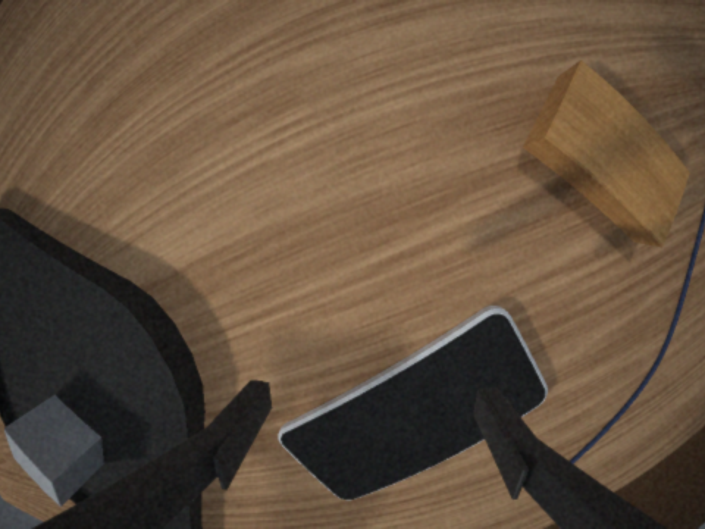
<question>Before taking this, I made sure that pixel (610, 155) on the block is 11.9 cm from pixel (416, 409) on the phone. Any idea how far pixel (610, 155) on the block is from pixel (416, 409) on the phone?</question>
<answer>11.9 cm</answer>
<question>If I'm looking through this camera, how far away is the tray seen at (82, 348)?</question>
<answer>13.9 cm</answer>
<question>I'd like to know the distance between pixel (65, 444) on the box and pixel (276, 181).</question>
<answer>21 cm</answer>
